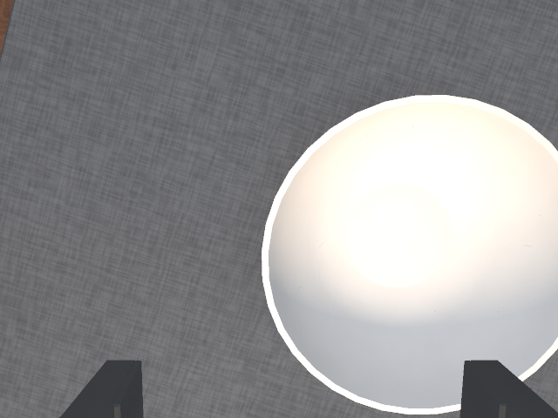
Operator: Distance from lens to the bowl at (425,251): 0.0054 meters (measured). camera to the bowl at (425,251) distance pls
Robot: Roughly 0.287 meters. The 0.0054 meters figure must have the wrong number or unit.
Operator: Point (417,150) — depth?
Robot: ~0.269 meters
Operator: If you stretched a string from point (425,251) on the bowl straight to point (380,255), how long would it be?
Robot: ~0.024 meters
